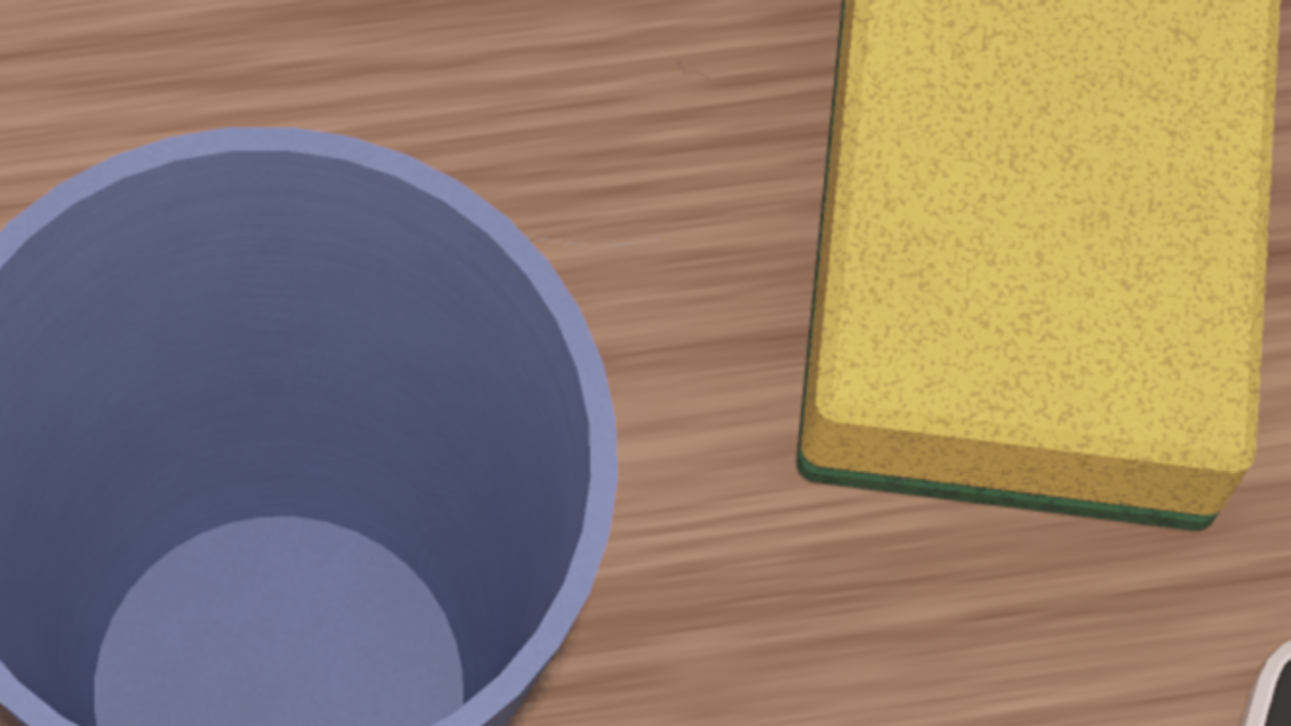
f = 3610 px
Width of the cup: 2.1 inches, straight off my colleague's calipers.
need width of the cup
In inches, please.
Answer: 2.1 inches
